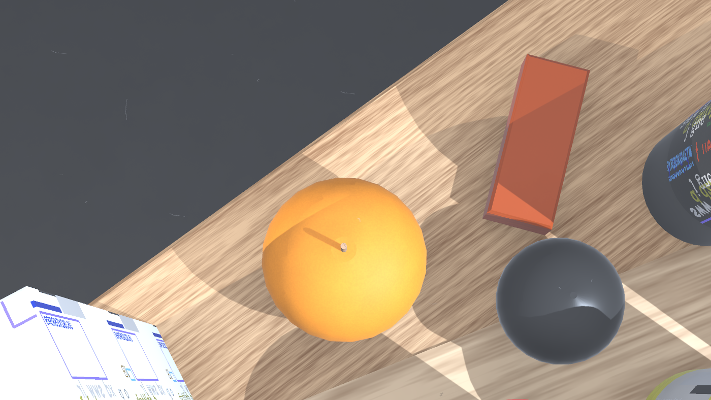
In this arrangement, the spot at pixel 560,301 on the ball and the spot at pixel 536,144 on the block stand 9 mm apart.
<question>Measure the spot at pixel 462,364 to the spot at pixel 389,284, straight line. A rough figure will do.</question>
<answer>Close to 8 centimetres.</answer>
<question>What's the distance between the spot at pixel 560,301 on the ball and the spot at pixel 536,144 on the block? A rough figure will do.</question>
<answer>That 9 mm doesn't fit this picture. I'd estimate 9 centimetres.</answer>
